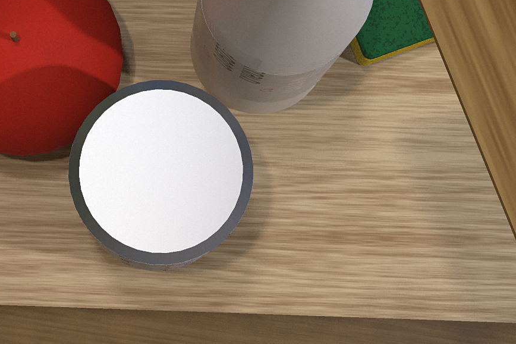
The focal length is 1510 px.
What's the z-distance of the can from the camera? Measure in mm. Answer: About 535 mm.
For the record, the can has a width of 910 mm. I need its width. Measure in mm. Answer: It looks closer to 66 mm, so I'd double-check that 910 mm.
